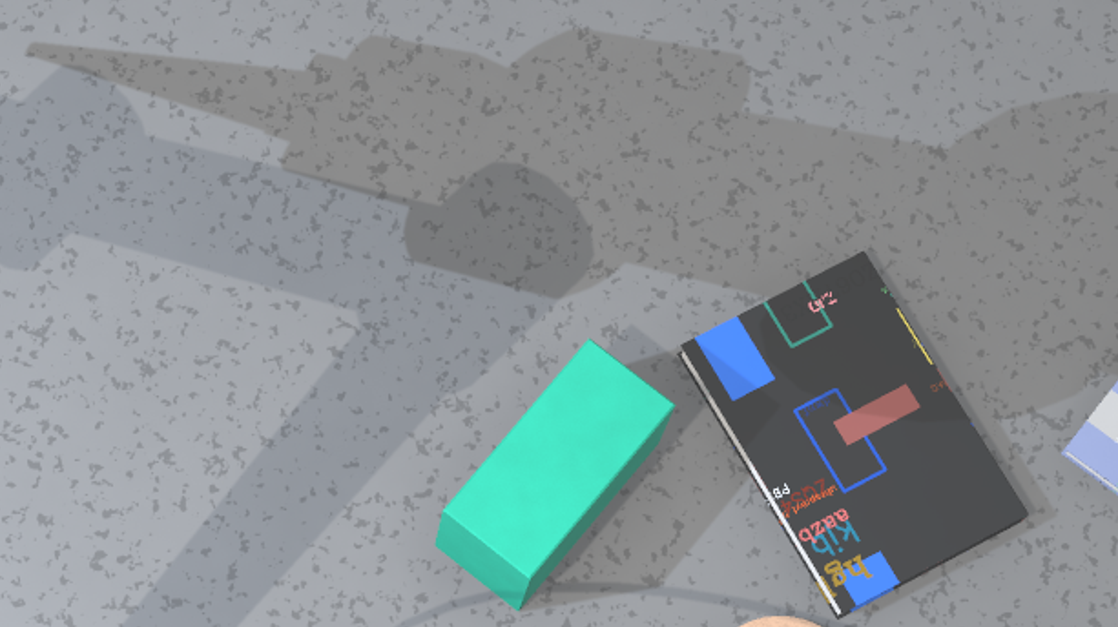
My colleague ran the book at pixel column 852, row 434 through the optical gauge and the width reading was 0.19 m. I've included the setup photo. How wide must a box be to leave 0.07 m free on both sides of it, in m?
0.33

